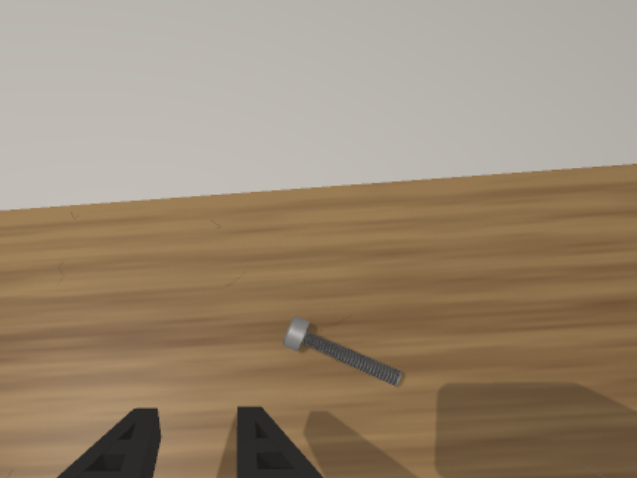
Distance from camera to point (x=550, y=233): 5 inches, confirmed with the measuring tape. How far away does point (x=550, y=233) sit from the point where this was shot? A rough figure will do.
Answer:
5 inches
